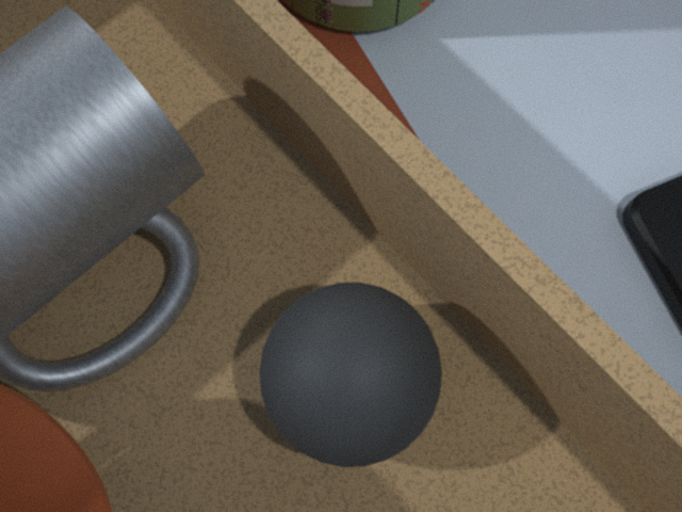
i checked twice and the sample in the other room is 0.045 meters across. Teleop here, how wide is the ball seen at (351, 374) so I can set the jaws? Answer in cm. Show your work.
Depth ~ 20.2 cm
Opposite edges: (260, 374), (441, 374)
Span in the image = 441 - 260 = 181 px
Focal length ~ 680 px
Physical span = depth * span in the image / focal length = 20.2 * 181 / 680 = 5.4 cm
